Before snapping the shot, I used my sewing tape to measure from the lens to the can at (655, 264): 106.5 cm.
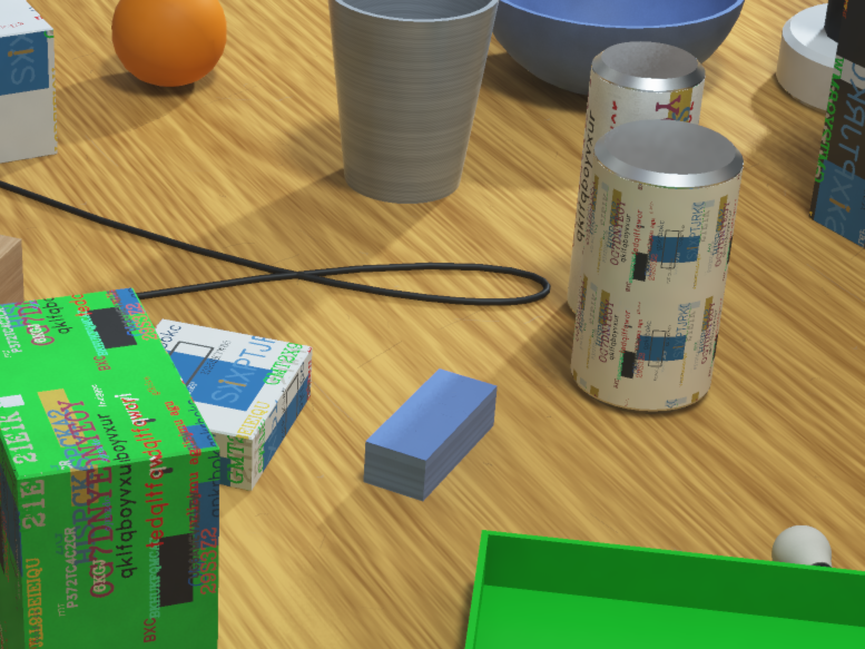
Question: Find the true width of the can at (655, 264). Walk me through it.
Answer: Distance from the camera ≈ 106.5 cm (as stated)
Opposite edges: (582, 256), (726, 277)
Apparent size = √((726 − 582)² + (277 − 256)²) = 146 px
Focal length ≈ 2210 px
Physical size = distance from the camera × apparent size ÷ focal length = 106.5 × 146 ÷ 2210 = 7.0 cm
